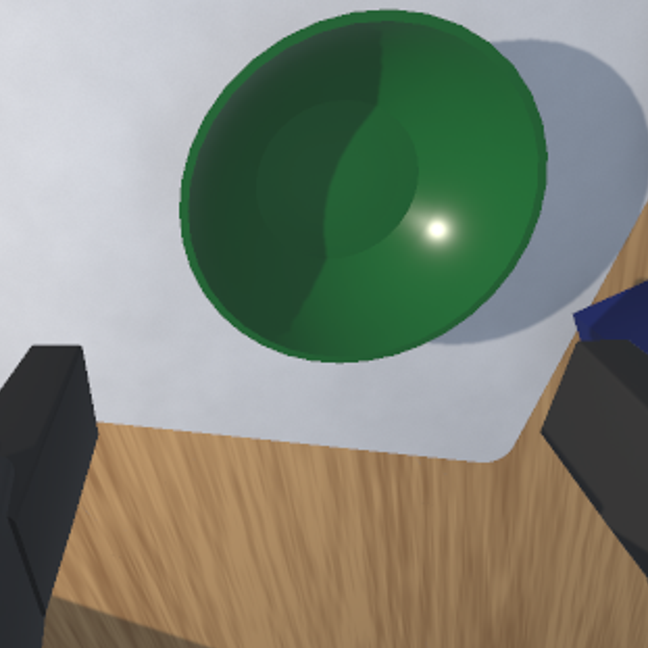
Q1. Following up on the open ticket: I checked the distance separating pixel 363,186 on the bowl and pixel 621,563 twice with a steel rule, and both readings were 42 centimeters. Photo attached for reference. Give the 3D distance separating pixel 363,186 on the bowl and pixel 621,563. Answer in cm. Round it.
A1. Between pixel 363,186 on the bowl and pixel 621,563, the distance is 42 centimeters.

